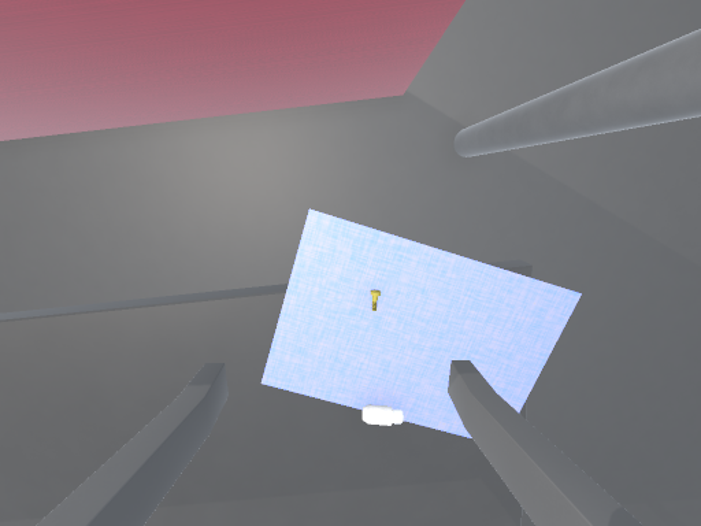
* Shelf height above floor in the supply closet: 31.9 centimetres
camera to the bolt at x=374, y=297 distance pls 34.5 centimetres.
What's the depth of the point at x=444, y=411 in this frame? 39.3 centimetres.
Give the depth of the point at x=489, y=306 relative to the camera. 35.8 centimetres.
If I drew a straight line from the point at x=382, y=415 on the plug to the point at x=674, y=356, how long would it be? 153.7 centimetres.
